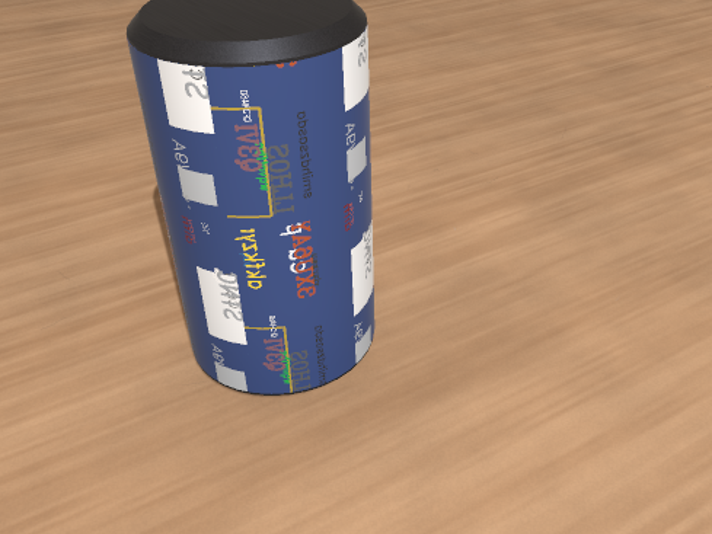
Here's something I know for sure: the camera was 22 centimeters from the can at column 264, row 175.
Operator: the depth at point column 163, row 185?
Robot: 23.9 centimeters from the camera.
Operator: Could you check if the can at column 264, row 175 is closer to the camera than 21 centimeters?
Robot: no
